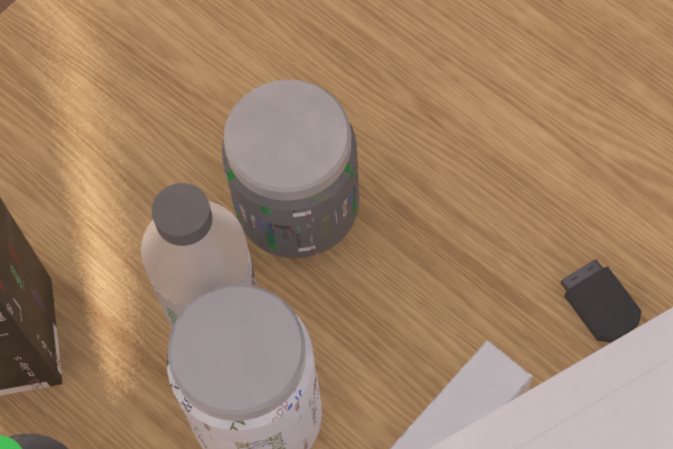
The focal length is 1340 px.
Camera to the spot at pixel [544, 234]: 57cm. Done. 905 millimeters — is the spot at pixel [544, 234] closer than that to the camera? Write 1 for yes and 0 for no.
1
